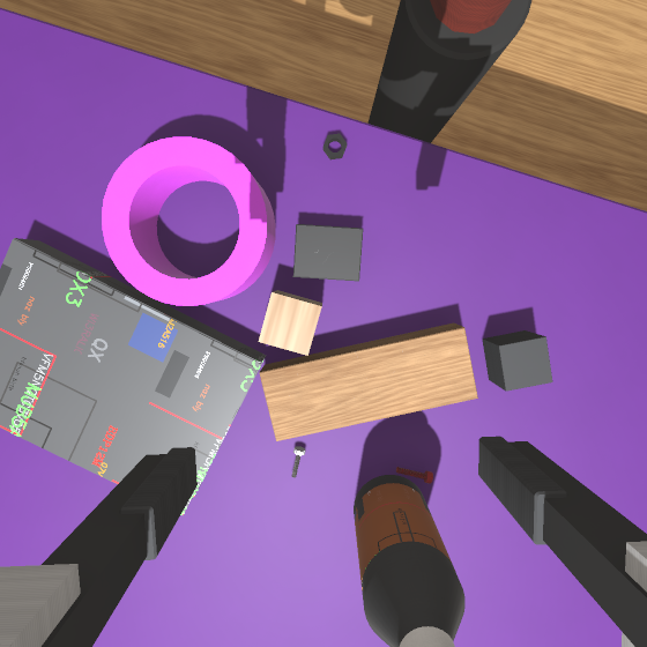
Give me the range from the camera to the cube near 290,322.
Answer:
309 millimetres
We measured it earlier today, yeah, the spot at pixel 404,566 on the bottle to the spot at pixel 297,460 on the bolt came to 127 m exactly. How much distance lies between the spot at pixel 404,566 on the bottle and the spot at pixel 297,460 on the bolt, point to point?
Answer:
Roughly 127 millimetres. The 127 m figure must have the wrong number or unit.
